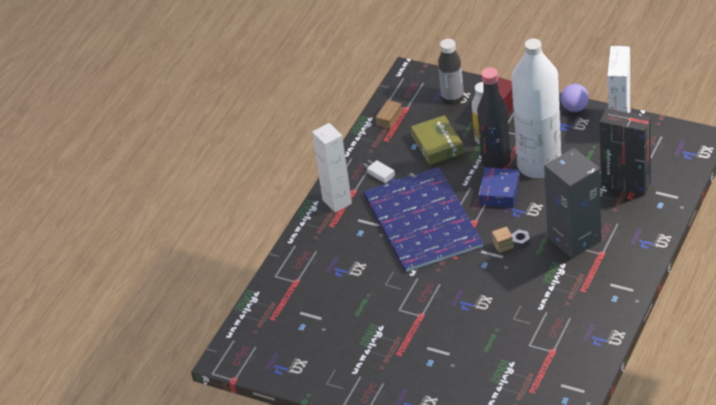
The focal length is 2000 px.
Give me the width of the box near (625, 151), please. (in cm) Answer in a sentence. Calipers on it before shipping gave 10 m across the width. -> It looks closer to 10 cm, so I'd double-check that 10 m.
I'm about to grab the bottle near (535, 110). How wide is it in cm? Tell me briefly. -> Looks like 9 cm.
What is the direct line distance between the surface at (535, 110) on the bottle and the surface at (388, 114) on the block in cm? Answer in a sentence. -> It comes to 39 cm.
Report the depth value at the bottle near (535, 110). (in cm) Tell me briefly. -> Roughly 386 cm.
